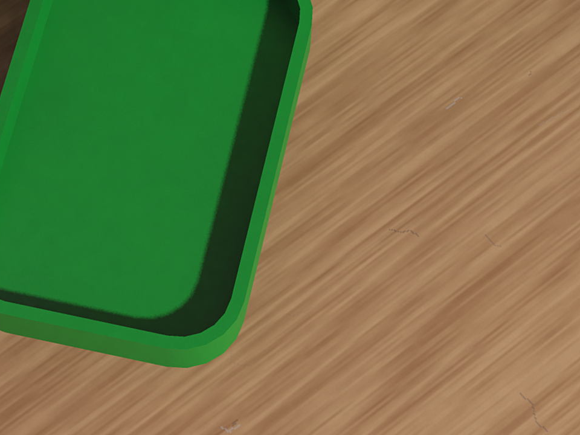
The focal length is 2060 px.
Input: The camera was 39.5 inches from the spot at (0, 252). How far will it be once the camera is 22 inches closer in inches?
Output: 17.5 inches.
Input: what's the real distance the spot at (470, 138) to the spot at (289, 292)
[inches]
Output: 4.9 inches.
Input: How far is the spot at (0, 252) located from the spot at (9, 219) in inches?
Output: 0.7 inches.
